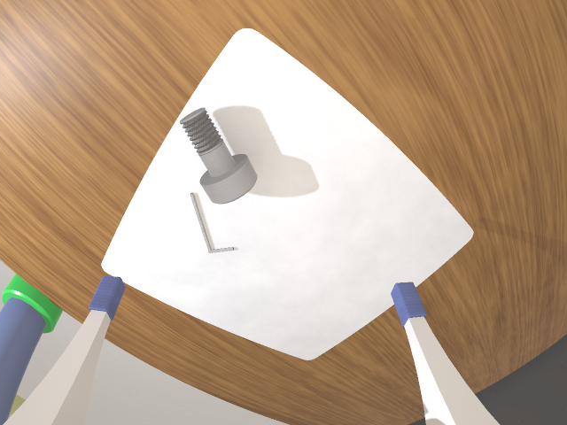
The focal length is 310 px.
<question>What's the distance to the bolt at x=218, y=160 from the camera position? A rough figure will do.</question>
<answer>20cm</answer>
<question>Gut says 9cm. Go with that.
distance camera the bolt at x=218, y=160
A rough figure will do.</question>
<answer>20cm</answer>
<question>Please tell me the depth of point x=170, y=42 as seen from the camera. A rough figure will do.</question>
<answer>17cm</answer>
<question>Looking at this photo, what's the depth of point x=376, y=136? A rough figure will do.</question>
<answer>22cm</answer>
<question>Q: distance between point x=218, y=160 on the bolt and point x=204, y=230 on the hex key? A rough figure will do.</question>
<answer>8cm</answer>
